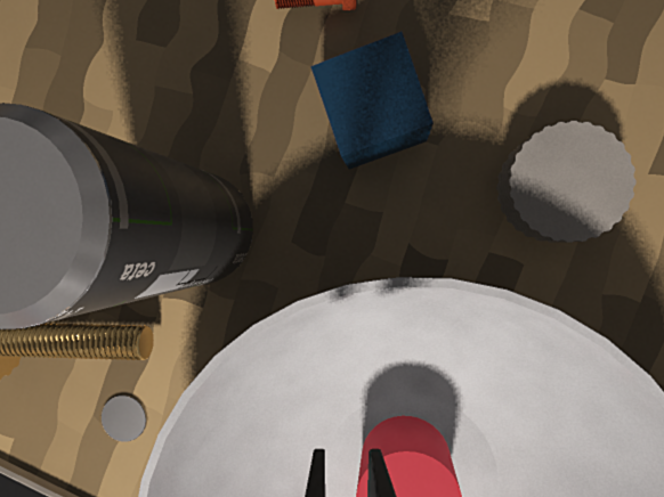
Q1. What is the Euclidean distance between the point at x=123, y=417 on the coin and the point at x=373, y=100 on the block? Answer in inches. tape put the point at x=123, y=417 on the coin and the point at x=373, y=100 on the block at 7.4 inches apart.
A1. 7.4 inches

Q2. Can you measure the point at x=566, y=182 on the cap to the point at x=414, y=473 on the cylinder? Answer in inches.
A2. 5 inches

